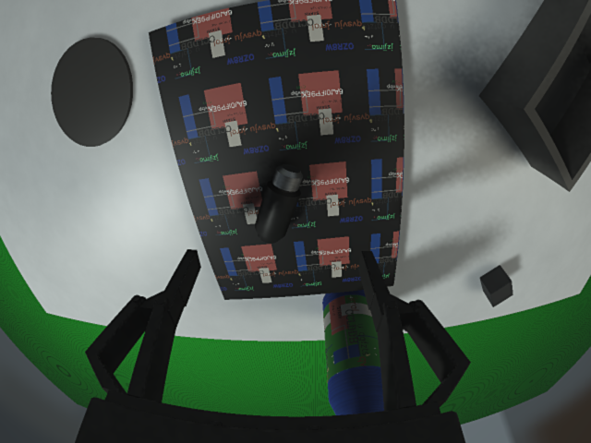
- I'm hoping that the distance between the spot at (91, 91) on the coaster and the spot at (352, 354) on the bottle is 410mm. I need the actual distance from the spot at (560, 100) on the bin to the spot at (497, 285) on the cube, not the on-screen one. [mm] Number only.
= 188
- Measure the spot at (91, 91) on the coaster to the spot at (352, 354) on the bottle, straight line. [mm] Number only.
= 277
